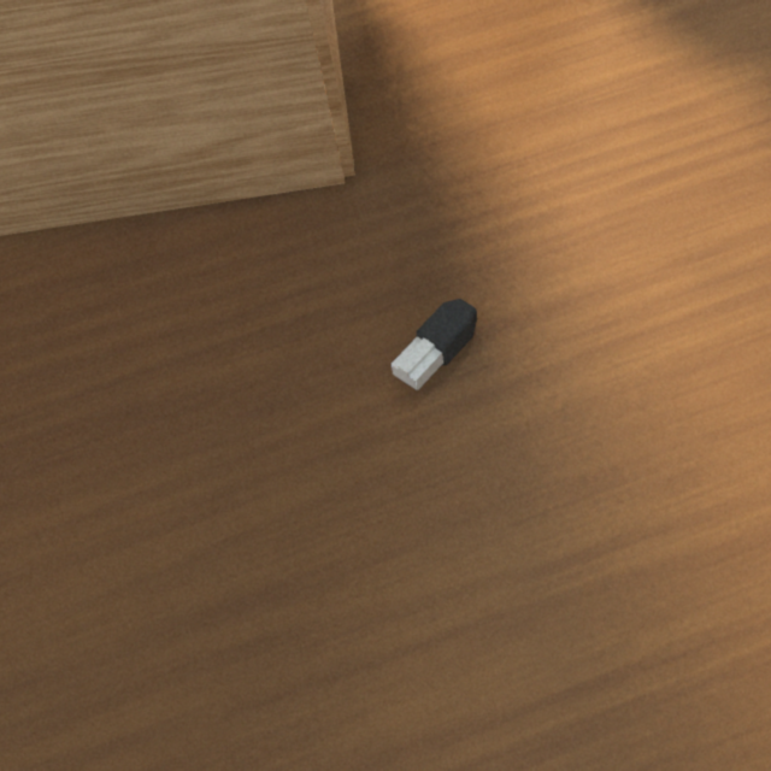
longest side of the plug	38 mm
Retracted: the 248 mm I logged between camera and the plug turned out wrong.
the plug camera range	425 mm
